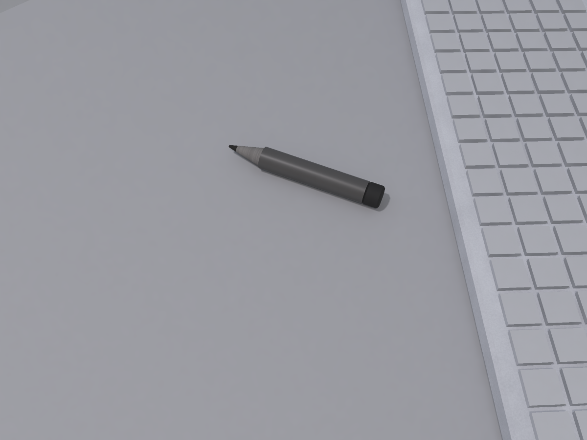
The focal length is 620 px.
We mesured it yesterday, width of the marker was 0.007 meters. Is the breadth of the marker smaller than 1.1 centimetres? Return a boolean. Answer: True
